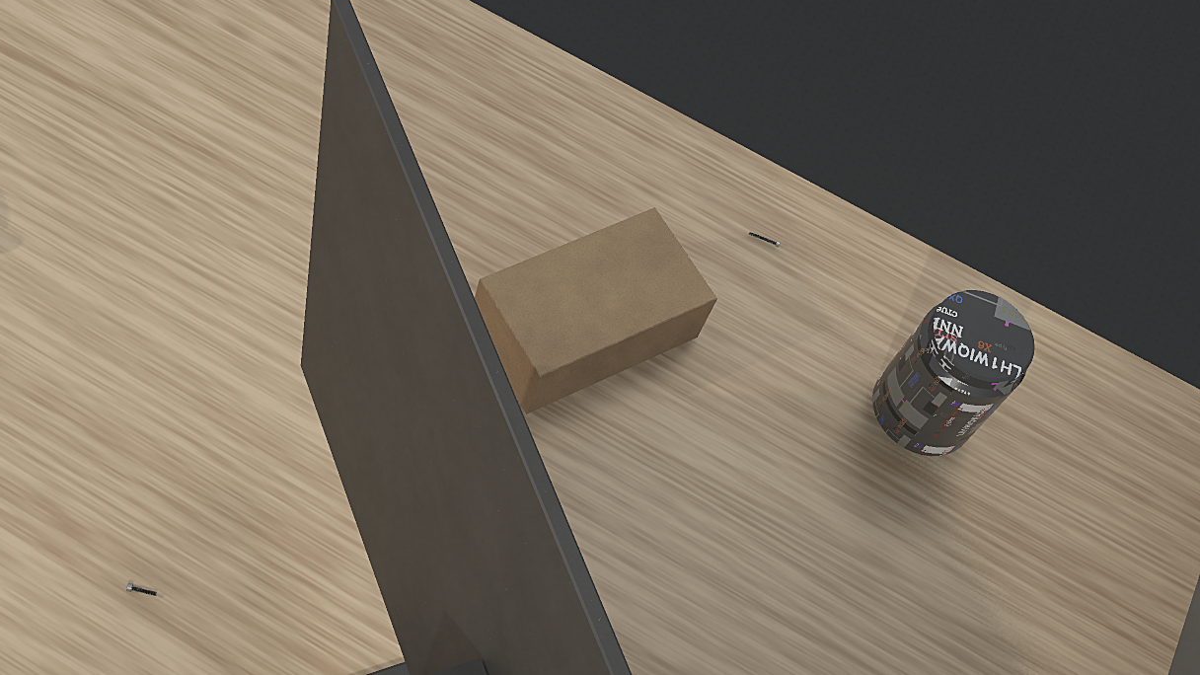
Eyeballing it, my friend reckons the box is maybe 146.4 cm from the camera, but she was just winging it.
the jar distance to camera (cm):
111.2
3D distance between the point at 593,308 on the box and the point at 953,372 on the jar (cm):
25.9
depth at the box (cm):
115.9
